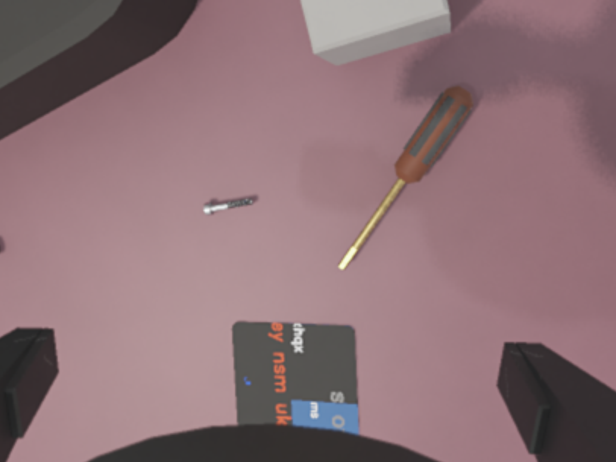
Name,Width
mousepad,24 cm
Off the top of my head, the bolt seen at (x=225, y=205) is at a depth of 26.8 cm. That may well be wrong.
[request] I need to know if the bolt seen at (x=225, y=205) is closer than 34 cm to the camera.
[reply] Yes
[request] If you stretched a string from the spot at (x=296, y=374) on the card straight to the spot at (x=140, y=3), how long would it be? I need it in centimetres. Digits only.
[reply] 16.2
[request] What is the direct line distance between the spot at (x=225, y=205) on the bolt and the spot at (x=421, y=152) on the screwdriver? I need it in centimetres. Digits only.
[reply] 8.4
